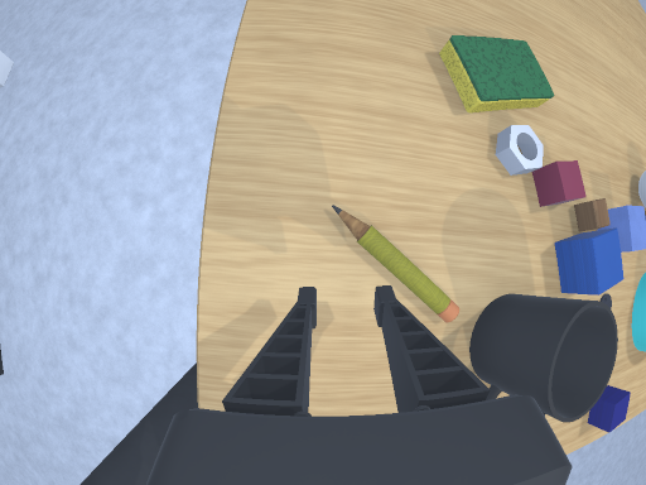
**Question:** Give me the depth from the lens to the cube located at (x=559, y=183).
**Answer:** Roughly 8 in

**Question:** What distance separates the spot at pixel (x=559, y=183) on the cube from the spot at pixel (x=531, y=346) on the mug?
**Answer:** Roughly 6 in

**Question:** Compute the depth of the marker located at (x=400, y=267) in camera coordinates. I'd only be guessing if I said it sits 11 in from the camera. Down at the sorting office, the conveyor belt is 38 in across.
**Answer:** Roughly 8 in

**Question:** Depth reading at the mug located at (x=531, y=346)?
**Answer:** Roughly 6 in

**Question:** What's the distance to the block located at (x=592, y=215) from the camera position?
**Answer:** Roughly 8 in

